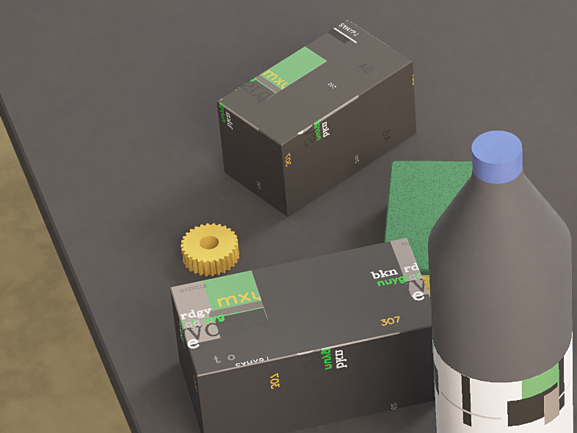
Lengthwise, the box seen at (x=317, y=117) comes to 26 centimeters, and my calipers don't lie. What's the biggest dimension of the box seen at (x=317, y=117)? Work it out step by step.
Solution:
Real span ≈ 26.0 cm (given)
No estimate is needed, so the answer is 26.0 cm.
